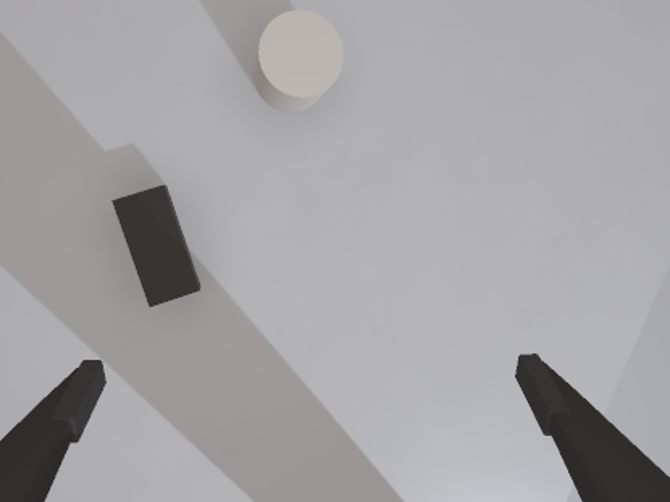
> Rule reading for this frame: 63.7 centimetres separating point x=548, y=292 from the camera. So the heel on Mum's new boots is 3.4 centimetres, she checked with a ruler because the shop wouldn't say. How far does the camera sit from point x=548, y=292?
You said it's 63.7 centimetres.
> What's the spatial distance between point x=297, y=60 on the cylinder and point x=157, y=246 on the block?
Straight line: 20.4 centimetres.
